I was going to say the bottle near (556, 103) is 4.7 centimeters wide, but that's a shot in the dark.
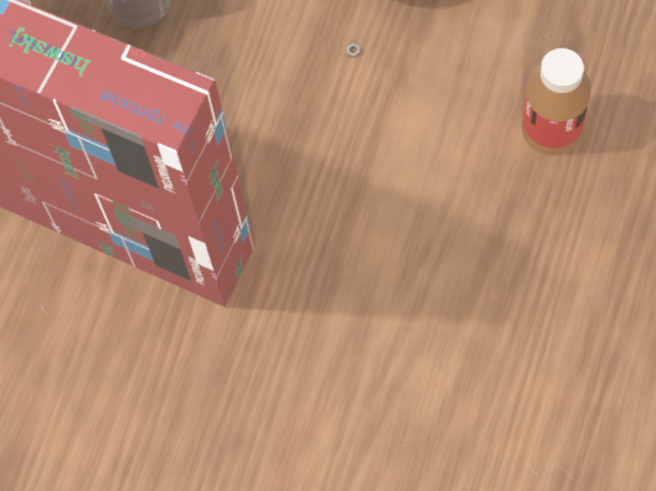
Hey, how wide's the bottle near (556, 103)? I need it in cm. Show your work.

Depth ≈ 133.4 cm
Edges: (526, 96), (587, 107)
Size in the image = √((587 - 526)² + (107 - 96)²) = 62 px
Focal length ≈ 1800 px
True size = depth · size in the image / focal length = 133.4 · 62 / 1800 = 4.6 cm
